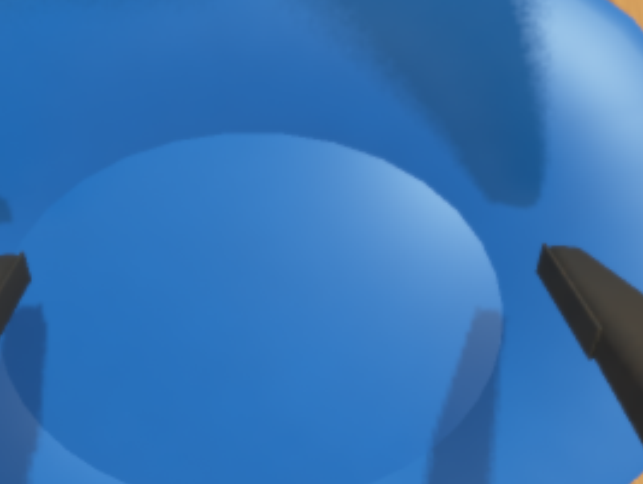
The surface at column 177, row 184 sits 0.132 m from the camera.
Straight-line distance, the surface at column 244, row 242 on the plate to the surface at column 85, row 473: 0.094 m.
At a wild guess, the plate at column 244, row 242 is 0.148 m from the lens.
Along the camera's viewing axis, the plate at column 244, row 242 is 0.142 m out.
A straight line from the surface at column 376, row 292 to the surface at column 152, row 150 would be 0.064 m long.
